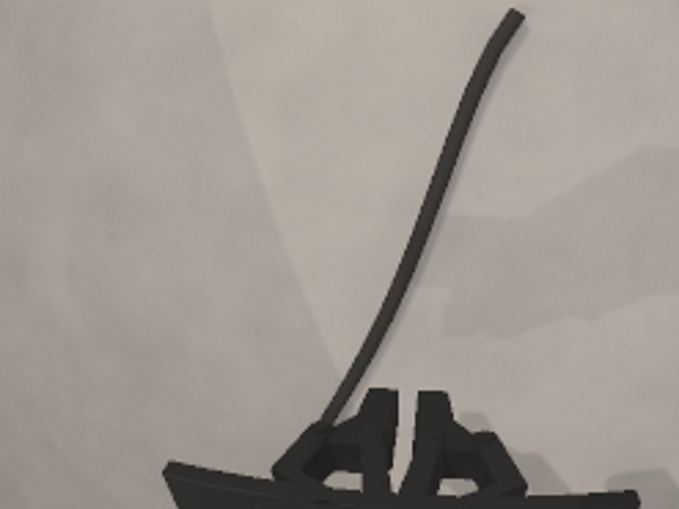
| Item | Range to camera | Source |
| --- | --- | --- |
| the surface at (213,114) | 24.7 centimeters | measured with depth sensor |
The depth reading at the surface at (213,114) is 24.7 centimeters.
